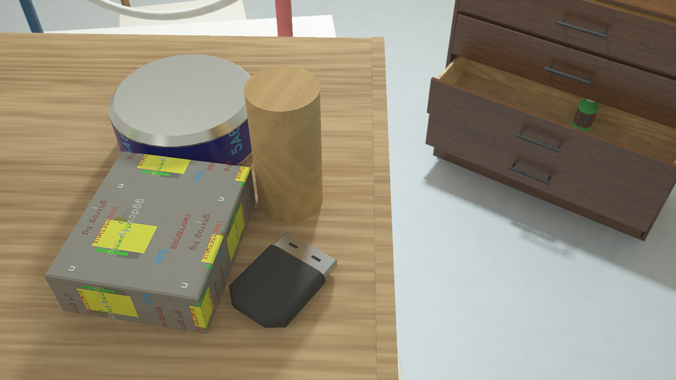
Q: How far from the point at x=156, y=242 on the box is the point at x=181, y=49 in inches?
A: 8.2 inches
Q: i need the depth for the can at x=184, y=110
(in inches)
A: 13.9 inches
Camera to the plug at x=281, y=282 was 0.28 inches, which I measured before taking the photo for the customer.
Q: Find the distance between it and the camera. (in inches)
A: Roughly 11.9 inches. The 0.28 inches figure must have the wrong number or unit.
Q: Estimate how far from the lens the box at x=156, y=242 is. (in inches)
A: 11.6 inches
